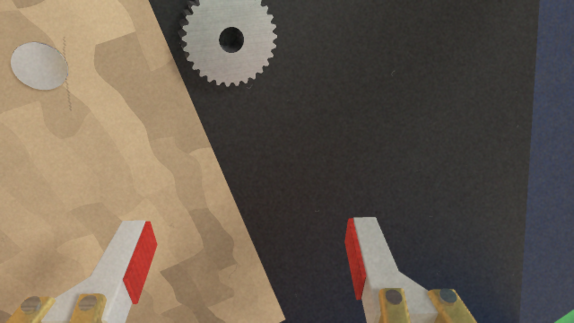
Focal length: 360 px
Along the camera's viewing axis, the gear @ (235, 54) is 18cm out.
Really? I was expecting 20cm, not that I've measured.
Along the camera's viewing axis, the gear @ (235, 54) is 18cm out.
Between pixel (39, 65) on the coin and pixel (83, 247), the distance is 11cm.
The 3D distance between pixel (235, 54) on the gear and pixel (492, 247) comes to 39cm.
